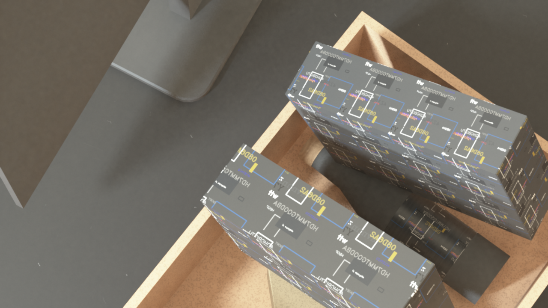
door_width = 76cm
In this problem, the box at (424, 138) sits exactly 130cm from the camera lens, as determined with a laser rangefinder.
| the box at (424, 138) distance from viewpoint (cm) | 130 |
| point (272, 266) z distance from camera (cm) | 141 |
